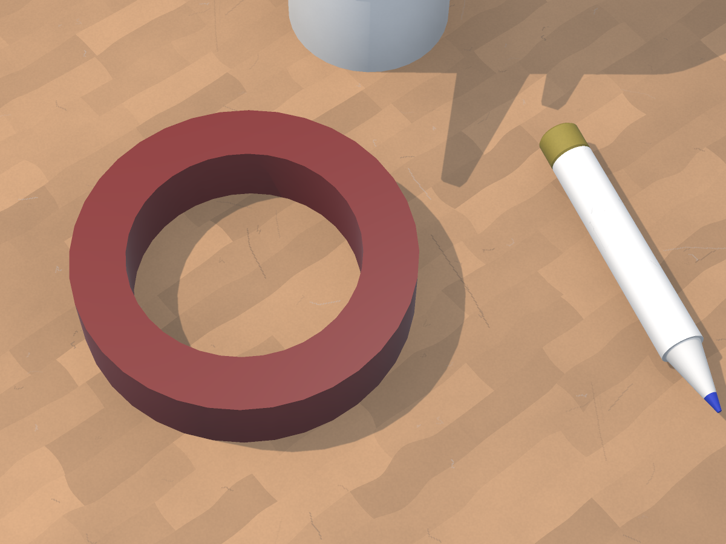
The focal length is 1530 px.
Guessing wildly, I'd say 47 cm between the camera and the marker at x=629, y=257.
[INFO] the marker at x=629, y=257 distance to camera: 50.1 cm
